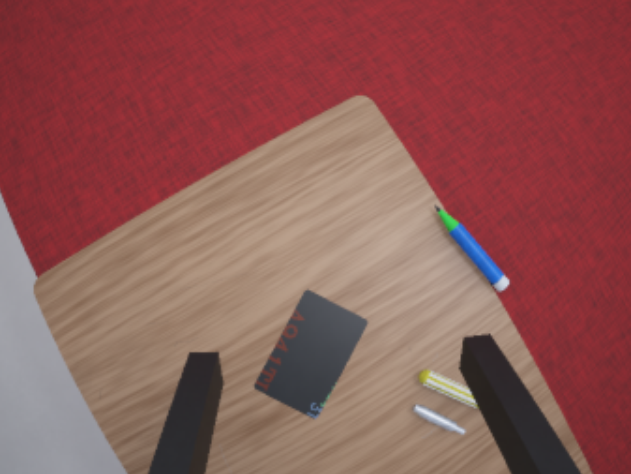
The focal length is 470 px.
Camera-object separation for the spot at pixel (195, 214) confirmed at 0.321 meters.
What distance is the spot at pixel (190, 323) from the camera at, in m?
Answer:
The camera is 0.309 meters from the spot at pixel (190, 323).
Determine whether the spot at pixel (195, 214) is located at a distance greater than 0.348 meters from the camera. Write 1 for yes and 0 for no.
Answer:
0
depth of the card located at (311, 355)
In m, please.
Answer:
That's 0.309 meters.
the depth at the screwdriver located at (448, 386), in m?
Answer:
0.301 meters.
